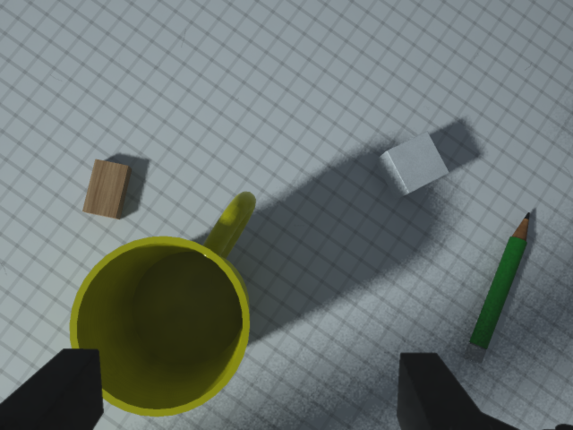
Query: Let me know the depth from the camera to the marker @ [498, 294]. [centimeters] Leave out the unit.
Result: 32.8
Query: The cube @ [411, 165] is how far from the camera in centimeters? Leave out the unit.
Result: 31.4
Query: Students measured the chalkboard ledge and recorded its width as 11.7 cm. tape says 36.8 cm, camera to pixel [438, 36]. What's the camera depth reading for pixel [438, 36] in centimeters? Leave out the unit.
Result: 36.8
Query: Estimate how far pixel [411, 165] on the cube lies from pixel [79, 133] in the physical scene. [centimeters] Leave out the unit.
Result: 21.9
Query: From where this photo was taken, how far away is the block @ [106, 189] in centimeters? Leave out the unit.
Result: 32.9
